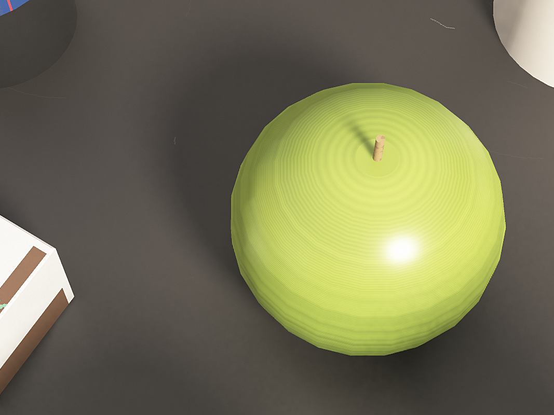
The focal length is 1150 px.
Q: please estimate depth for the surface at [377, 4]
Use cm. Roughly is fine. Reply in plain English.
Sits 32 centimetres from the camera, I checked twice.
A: The distance between the lens and the surface at [377, 4] is 32 centimetres.
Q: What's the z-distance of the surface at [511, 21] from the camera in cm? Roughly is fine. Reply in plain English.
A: The depth at the surface at [511, 21] is 30 centimetres.
